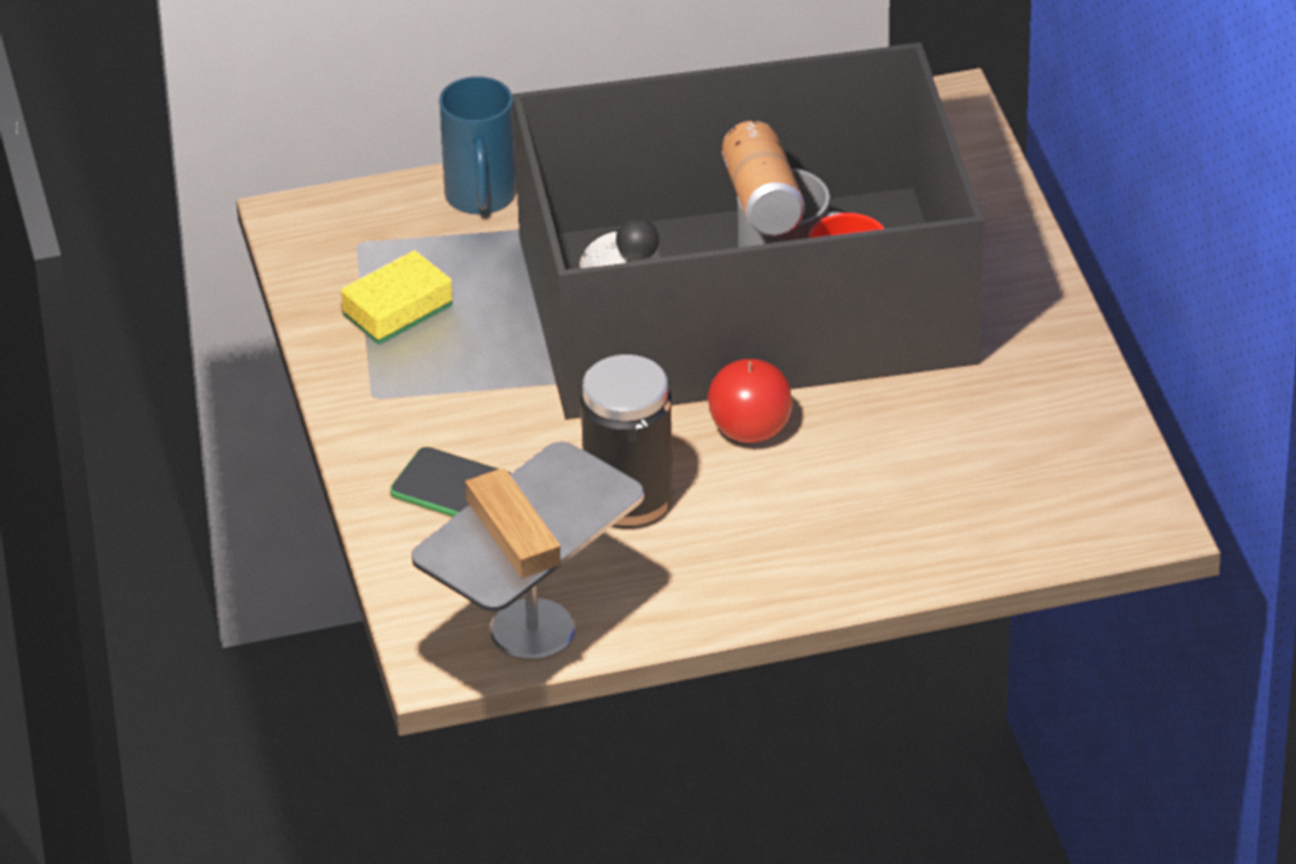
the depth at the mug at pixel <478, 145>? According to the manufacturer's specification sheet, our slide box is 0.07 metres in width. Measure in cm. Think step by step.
Physical span: about 6.7 cm
Edge pixels: (441, 146), (513, 143)
Span in pixels = sqrt((513 - 441)^2 + (146 - 143)^2) = 72 px
Focal length: about 5410 px
Depth = focal length * physical span / span in pixels = 5410 * 6.7 / 72 = 503.4 cm
